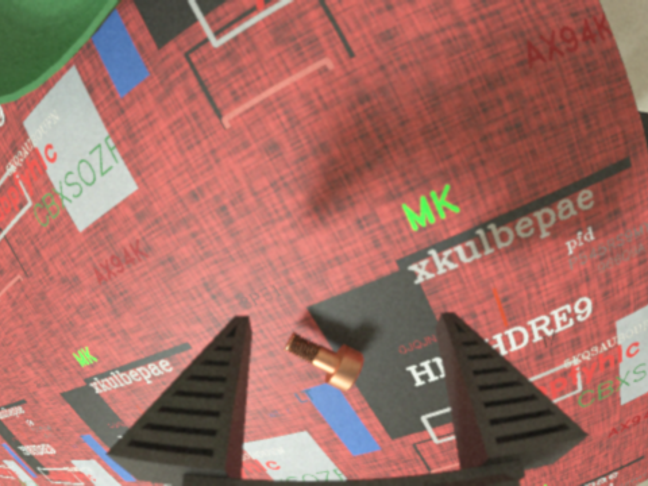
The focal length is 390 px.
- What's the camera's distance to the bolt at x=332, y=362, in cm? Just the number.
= 16.3
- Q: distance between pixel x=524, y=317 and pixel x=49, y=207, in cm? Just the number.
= 23.9
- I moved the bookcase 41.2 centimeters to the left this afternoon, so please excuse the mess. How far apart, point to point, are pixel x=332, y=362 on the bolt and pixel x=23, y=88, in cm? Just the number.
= 16.6
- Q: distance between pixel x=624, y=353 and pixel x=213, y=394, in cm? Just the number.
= 19.3
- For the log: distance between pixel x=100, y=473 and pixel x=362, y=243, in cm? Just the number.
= 32.8
